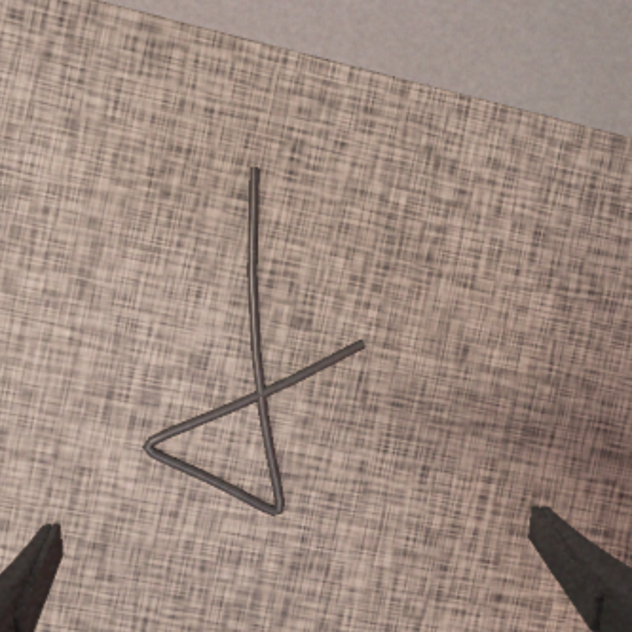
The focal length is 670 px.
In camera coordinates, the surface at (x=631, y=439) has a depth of 452 millimetres.
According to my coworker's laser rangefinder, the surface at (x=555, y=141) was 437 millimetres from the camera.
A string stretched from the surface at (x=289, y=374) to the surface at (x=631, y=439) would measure 224 millimetres.
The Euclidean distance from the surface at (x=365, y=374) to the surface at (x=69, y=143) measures 223 millimetres.
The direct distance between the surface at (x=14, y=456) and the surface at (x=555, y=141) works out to 379 millimetres.
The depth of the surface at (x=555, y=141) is 437 millimetres.
